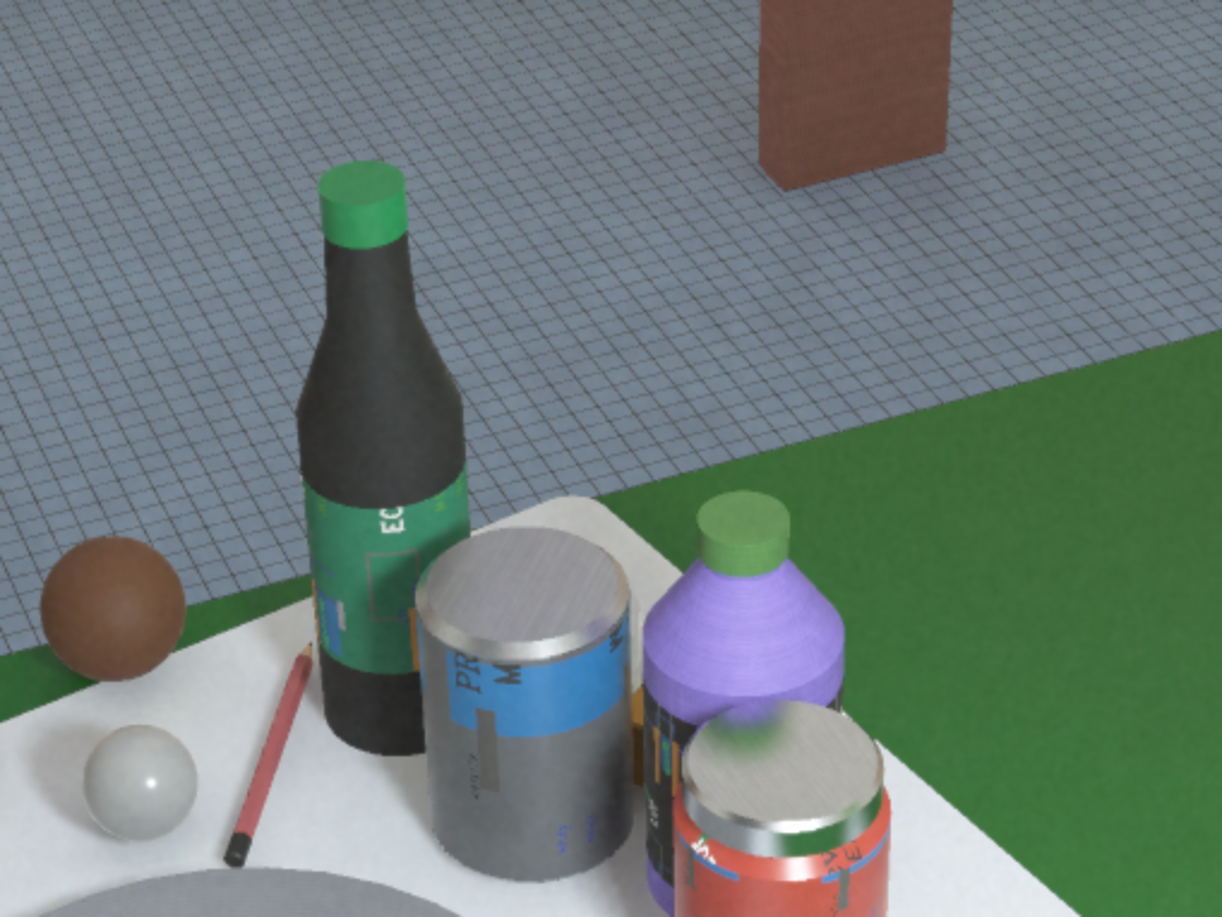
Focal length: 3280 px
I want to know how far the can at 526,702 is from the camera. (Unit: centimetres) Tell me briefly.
Looks like 111.6 centimetres.
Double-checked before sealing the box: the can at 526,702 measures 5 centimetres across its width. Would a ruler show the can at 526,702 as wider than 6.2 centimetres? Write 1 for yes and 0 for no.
0
